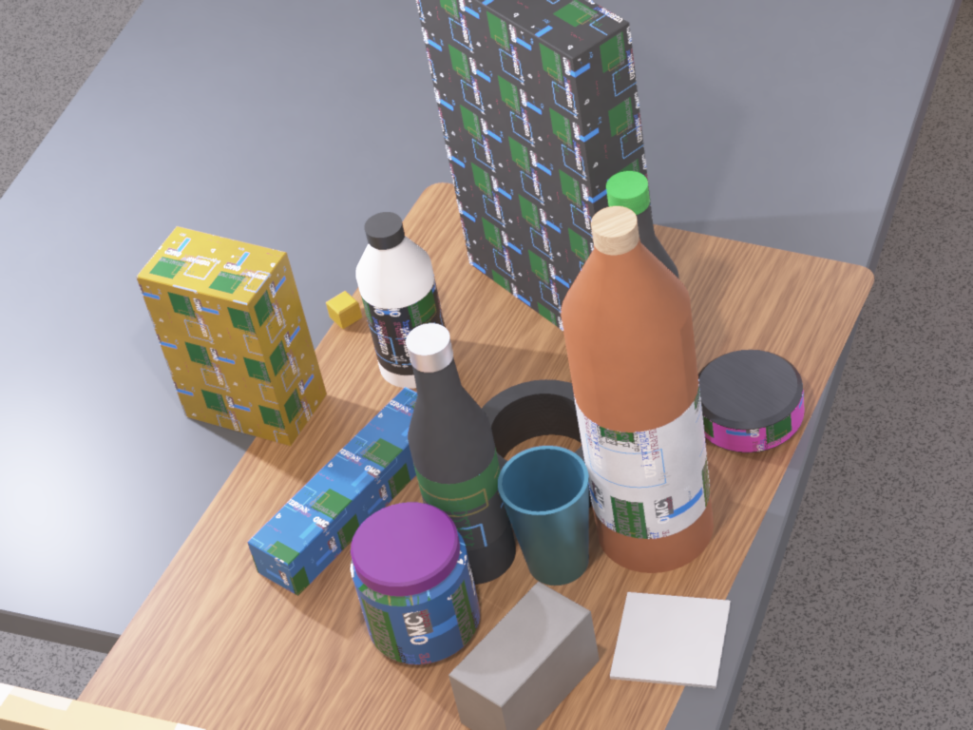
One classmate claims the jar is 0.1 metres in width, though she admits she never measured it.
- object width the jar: 0.08 metres.
